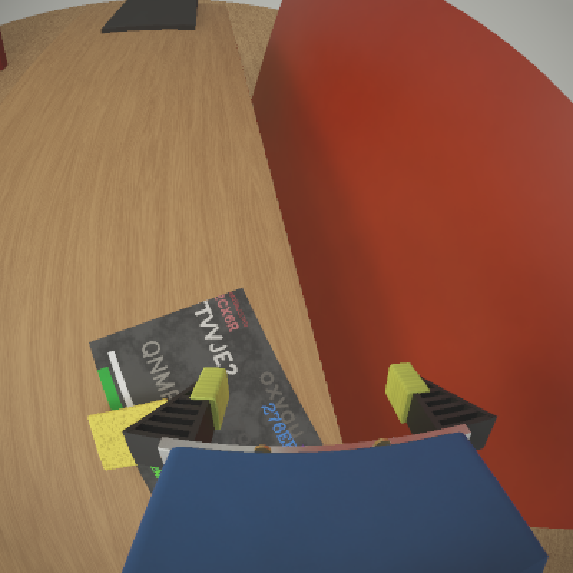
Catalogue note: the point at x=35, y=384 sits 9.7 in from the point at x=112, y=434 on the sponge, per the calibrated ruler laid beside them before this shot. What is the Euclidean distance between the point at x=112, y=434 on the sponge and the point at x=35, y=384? It's 9.7 in.
